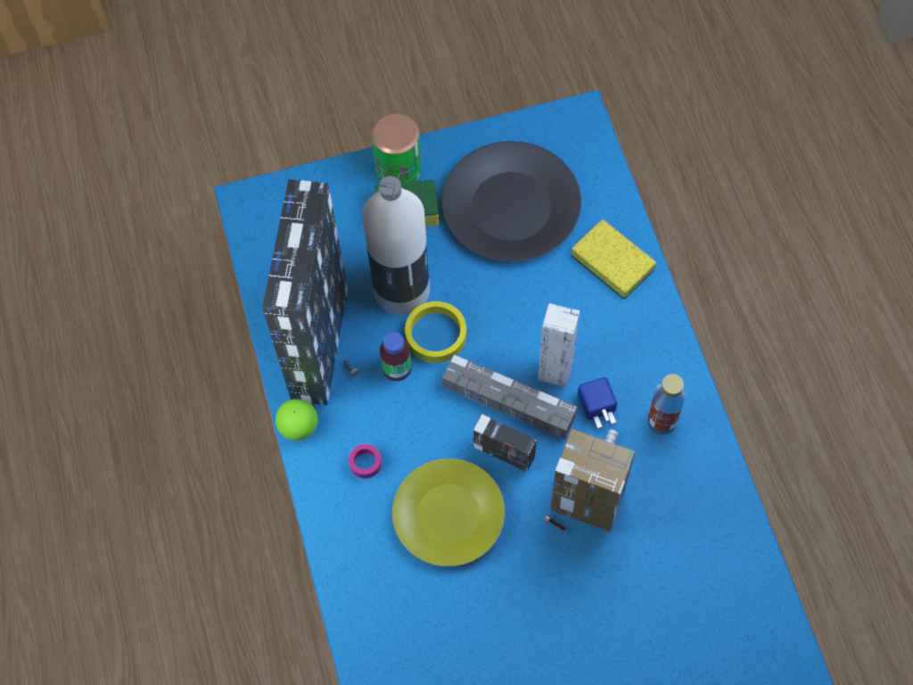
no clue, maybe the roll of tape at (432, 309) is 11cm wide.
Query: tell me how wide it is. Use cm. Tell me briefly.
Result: Around 9cm across.
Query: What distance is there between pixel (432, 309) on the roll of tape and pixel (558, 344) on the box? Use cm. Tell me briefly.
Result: 26cm or so.
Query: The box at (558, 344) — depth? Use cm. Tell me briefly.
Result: Roughly 209cm from the viewpoint.
